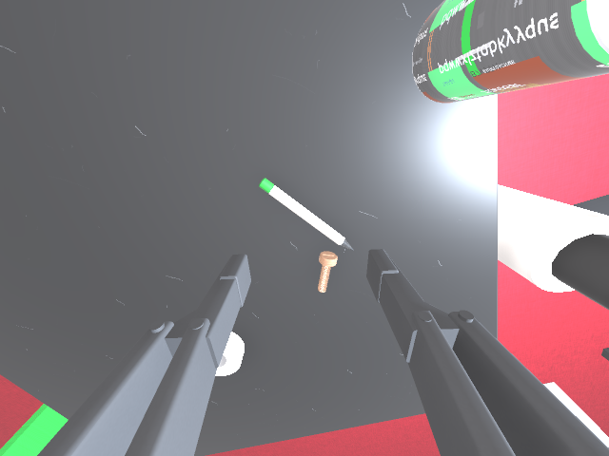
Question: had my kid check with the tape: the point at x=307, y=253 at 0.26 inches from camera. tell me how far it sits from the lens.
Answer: It looks closer to 9.4 inches, so I'd double-check that 0.26 inches.

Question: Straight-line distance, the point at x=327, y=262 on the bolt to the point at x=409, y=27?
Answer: 7.9 inches

